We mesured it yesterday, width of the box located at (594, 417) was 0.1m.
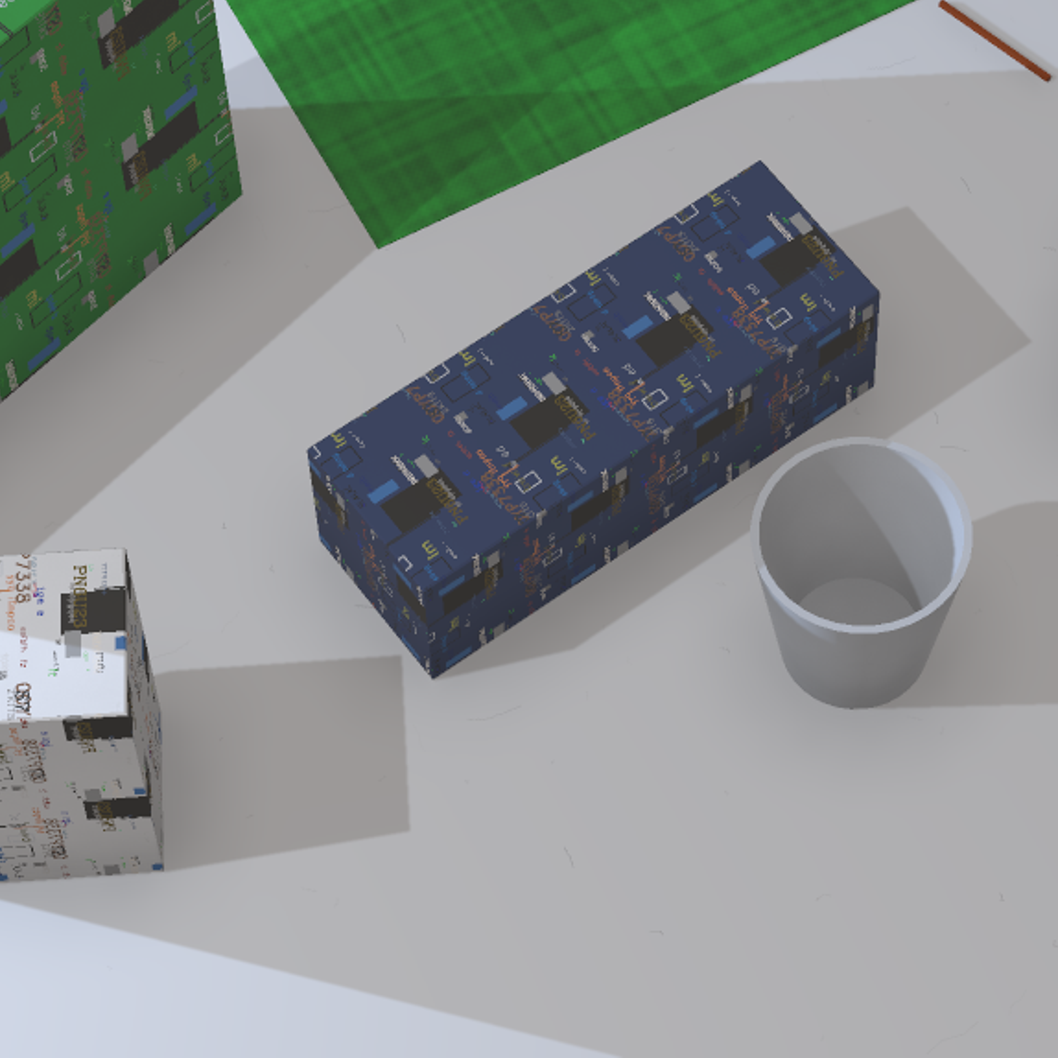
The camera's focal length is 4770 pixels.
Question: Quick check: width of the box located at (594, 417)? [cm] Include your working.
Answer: Actual span = 10.0 cm (your figure)
There's nothing to calculate: the width is 10.0 cm.
